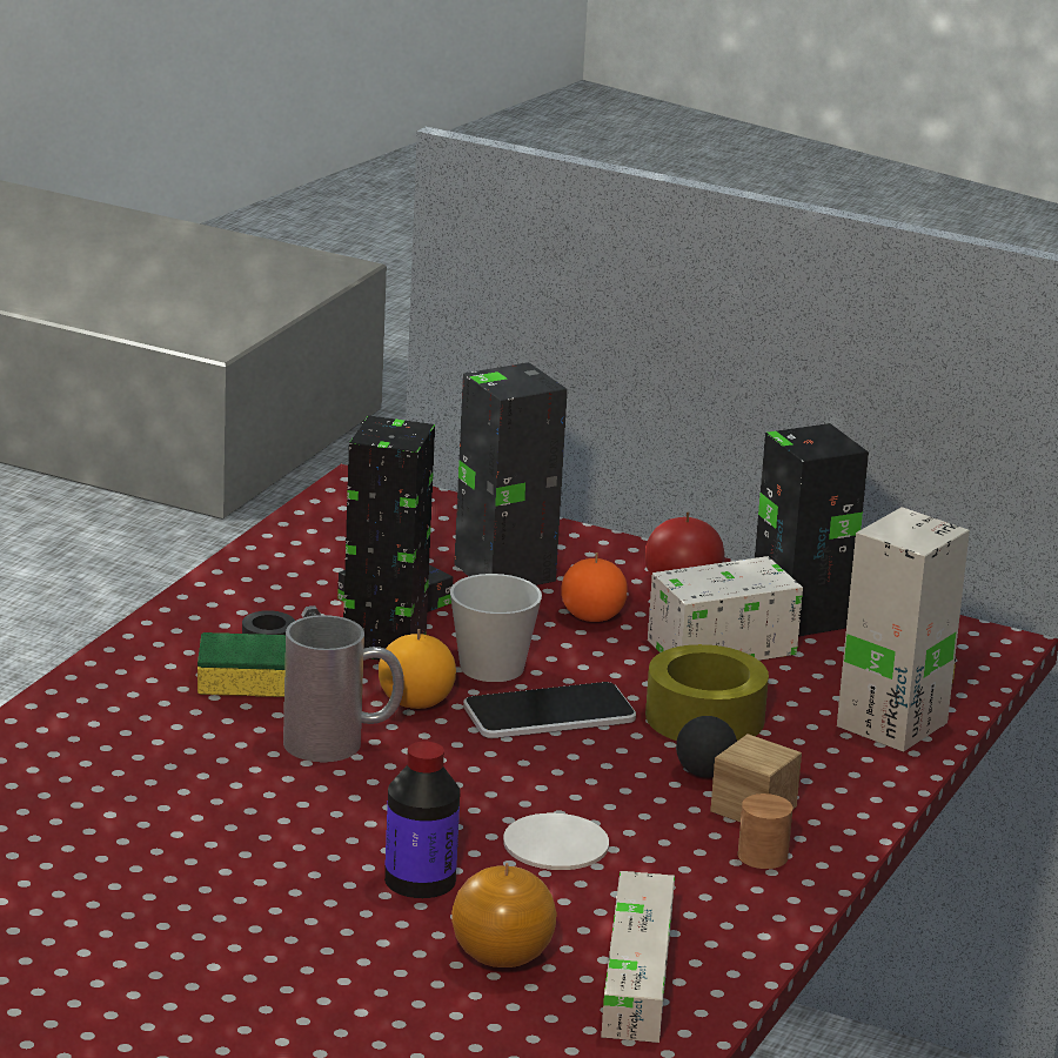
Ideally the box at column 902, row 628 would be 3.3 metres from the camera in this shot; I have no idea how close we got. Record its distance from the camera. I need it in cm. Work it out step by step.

Physical size ~ 21.5 cm
Edge pixels: (888, 746), (915, 511)
Apparent size = sqrt((915 - 888)**2 + (746 - 511)**2) = 237 px
Focal length ~ 3420 px
Depth = focal length * physical size / apparent size = 3420 * 21.5 / 237 = 310.3 cm
